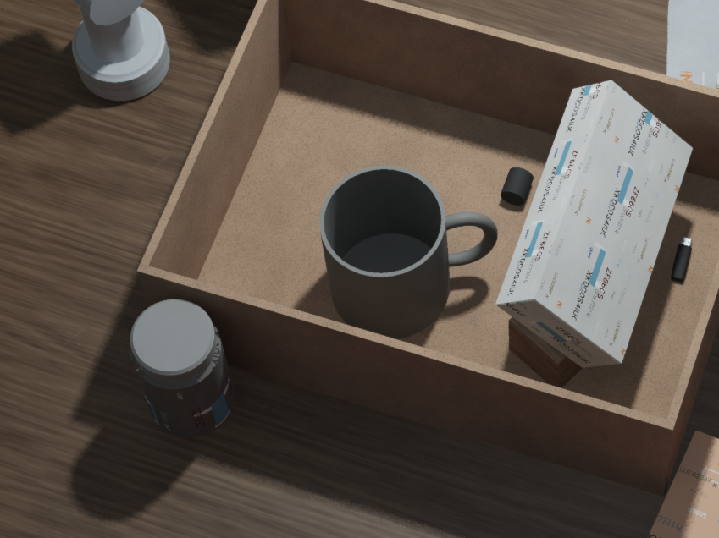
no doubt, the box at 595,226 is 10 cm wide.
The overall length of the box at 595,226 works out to 19 cm.
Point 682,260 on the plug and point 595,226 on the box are 13 cm apart.
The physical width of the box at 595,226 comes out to 10 cm.
